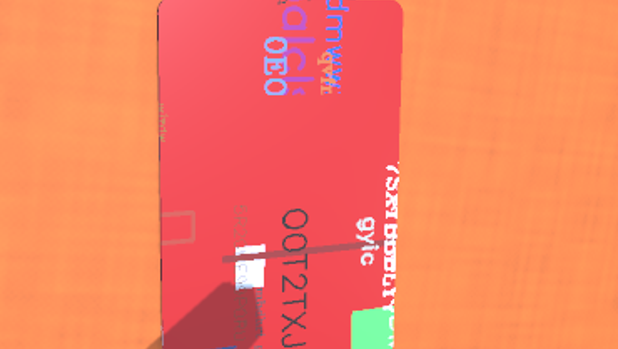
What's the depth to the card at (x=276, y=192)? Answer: 9.4 inches
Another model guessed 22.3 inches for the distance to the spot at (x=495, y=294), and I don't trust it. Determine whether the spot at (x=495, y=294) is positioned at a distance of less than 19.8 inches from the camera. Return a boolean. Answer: True
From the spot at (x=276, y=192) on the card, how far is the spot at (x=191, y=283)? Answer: 1 inch
